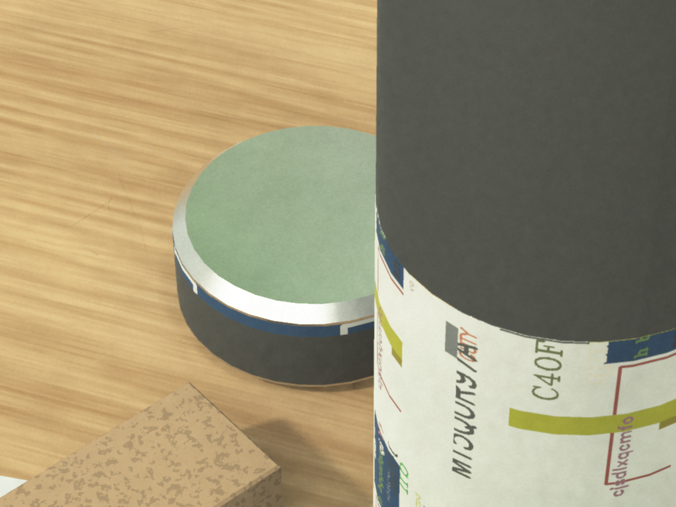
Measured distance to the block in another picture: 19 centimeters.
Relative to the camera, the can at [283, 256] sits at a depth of 64.8 centimeters.
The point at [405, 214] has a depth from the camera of 46.4 centimeters.
